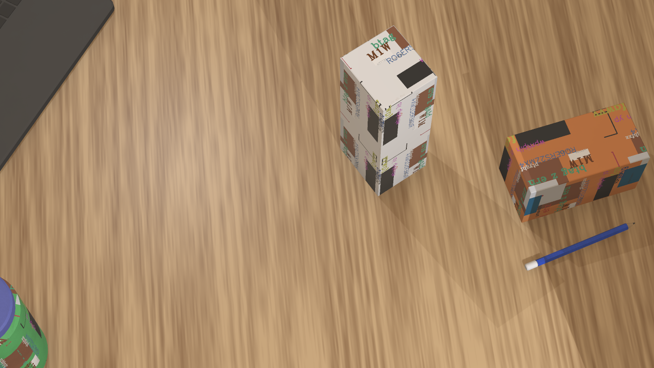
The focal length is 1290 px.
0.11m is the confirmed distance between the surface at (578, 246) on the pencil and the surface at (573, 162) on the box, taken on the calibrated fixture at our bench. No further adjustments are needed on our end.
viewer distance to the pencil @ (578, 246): 1.56m
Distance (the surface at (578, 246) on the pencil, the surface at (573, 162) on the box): 0.11m
